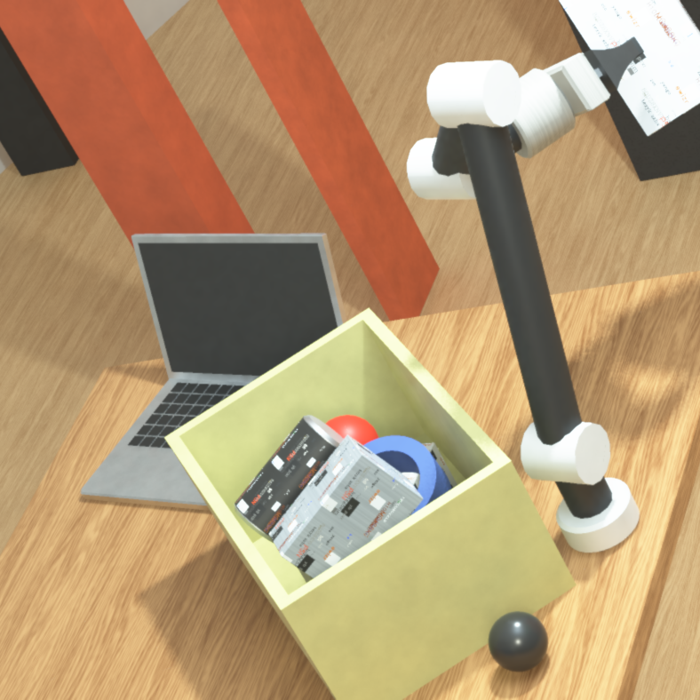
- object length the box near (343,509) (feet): 0.4
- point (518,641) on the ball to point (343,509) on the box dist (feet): 0.7
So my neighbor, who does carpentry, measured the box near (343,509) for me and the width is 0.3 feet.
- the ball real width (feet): 0.2
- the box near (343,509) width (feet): 0.3
